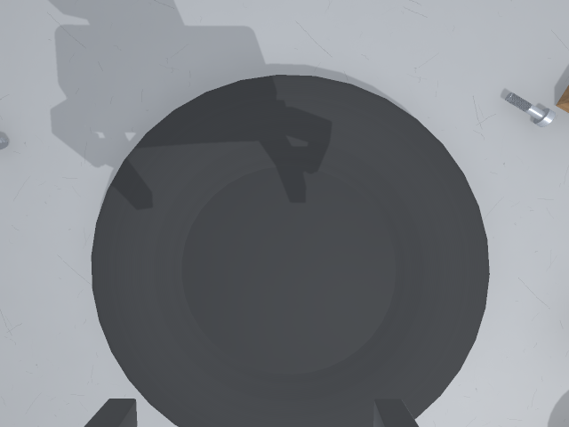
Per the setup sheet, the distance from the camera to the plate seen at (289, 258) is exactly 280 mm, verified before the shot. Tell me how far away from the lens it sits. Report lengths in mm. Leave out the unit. 280
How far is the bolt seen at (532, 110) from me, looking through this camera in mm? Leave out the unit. 256
